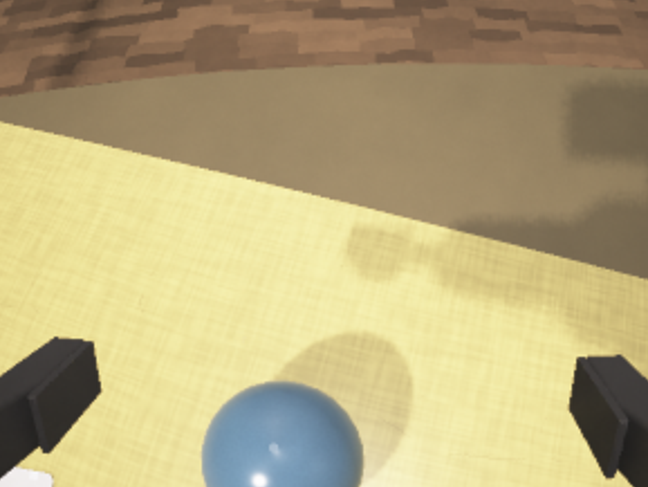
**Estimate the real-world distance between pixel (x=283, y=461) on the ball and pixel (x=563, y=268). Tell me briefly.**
The distance is about 16.3 cm.

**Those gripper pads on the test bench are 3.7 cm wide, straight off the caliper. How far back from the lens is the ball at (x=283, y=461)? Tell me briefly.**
It's 17 cm away.

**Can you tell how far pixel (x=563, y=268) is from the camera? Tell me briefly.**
Estimated at 26.1 cm.

